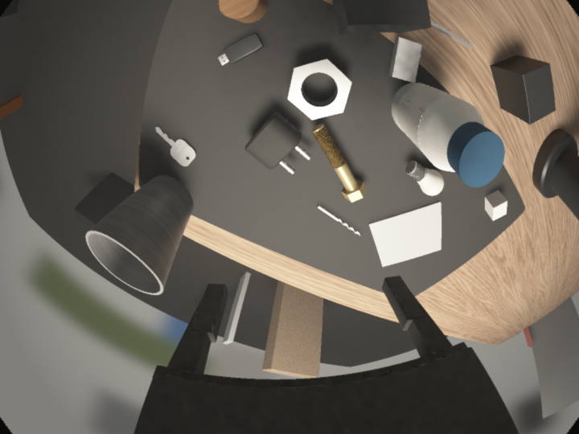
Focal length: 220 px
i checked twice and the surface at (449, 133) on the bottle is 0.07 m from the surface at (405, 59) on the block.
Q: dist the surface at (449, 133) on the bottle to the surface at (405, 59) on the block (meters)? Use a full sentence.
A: Taking depth into account, the surface at (449, 133) on the bottle and the surface at (405, 59) on the block are 0.07 m apart.
